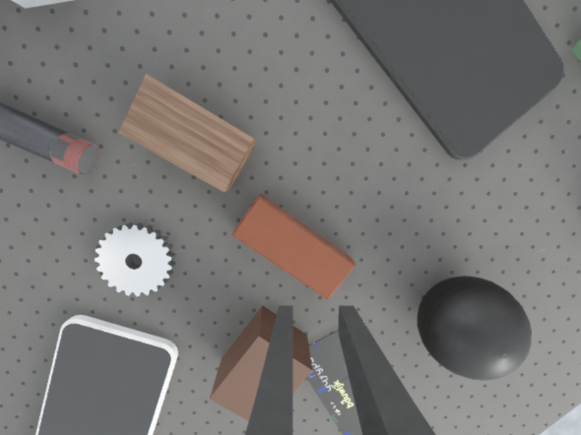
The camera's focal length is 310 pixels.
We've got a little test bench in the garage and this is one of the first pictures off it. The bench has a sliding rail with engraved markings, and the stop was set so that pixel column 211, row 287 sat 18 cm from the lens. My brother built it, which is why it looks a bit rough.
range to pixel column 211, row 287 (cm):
18
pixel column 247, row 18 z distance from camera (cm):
15.5
